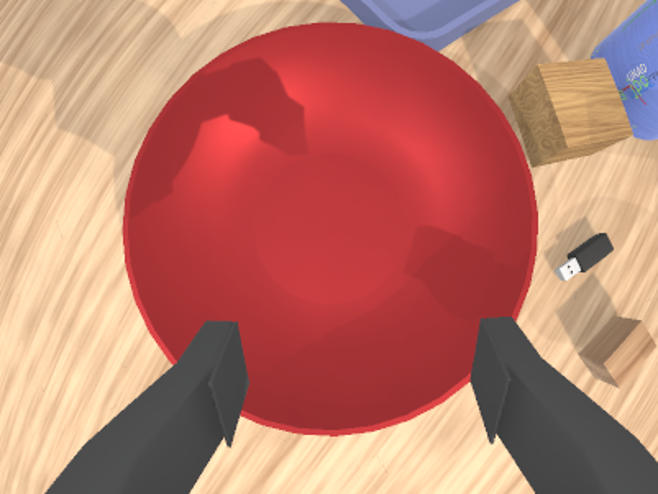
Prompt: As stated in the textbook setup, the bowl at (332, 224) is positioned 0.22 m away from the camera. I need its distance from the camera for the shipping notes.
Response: 0.22 m

